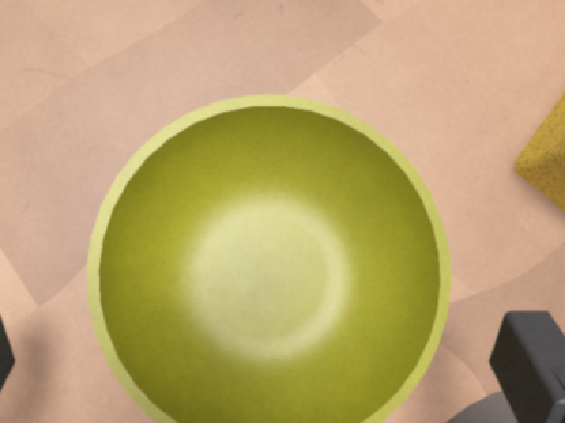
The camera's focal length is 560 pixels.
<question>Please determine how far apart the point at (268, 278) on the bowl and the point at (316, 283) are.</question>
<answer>0.015 meters</answer>
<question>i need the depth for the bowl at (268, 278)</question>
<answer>Close to 0.169 meters.</answer>
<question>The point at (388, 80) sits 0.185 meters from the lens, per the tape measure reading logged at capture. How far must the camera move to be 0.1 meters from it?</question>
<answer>Going by the figure you gave, it's 0.085 meters.</answer>
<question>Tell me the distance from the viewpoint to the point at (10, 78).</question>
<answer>0.167 meters.</answer>
